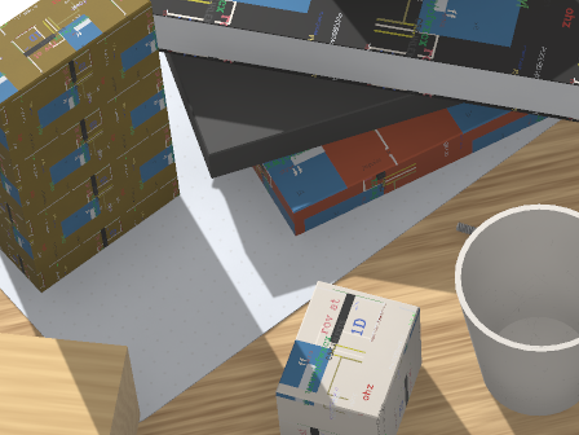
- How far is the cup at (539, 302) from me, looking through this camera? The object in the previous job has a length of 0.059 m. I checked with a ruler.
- 1.69 m
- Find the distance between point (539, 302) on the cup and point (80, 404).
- 0.25 m
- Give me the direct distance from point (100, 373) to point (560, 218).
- 0.24 m
